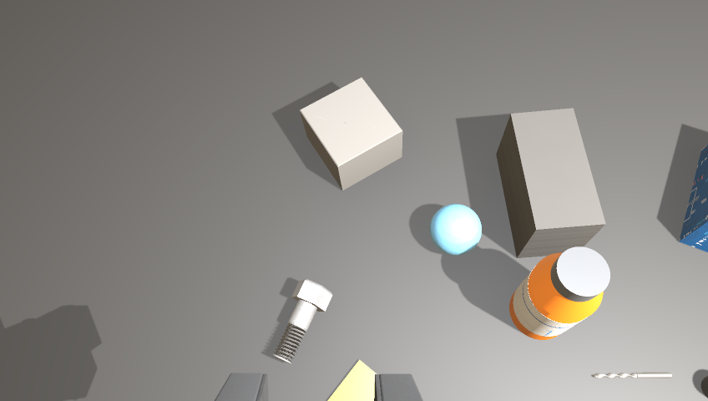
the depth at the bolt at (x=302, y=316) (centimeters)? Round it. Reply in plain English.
Approximately 39 centimetres.

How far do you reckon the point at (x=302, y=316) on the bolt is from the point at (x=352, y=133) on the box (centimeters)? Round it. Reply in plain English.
Somewhere around 15 centimetres.

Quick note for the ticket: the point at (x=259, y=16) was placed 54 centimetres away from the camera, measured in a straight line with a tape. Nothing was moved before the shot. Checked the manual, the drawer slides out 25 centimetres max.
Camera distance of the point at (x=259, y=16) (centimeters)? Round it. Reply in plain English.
Depth: 54 centimetres.

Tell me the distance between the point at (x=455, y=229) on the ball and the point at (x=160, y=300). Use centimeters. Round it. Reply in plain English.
I get 24 centimetres.

